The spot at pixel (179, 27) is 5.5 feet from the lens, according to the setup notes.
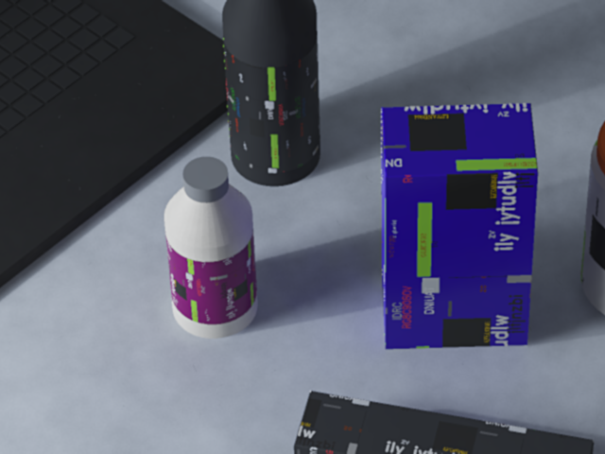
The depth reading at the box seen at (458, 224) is 4.7 feet.
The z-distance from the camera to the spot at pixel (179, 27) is 5.5 feet.
